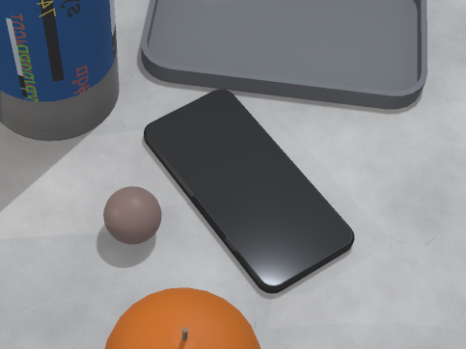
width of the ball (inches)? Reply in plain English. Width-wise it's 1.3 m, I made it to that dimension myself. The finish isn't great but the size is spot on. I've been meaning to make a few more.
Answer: That 1.3 m doesn't fit this picture. I'd estimate 1.3in.
